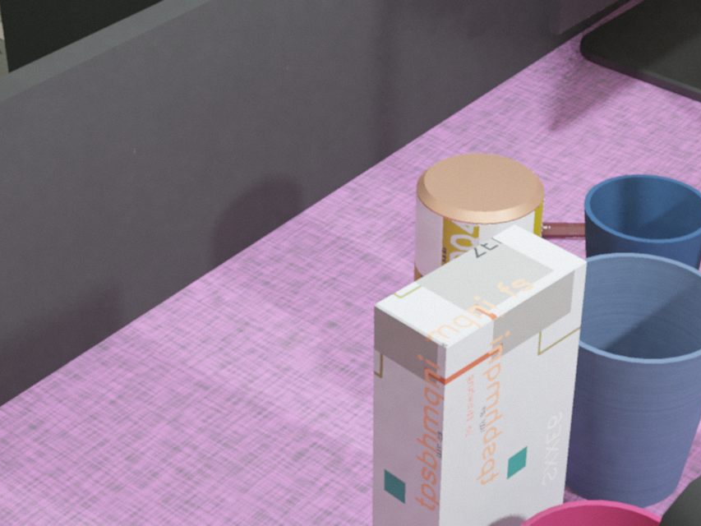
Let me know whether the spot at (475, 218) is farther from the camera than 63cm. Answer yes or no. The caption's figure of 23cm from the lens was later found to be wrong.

yes

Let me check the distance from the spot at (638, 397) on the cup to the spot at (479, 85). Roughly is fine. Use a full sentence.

The segment joining the spot at (638, 397) on the cup and the spot at (479, 85) has a length of 45cm.

